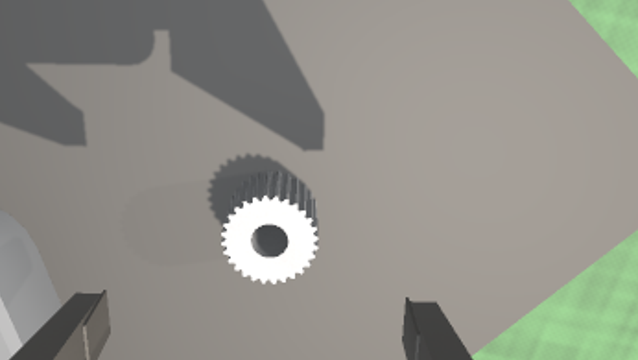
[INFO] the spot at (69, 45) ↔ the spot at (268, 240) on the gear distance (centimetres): 9.5
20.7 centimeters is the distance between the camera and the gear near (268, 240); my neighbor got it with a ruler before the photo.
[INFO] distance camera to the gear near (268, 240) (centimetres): 20.7
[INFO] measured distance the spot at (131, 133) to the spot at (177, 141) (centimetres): 1.7
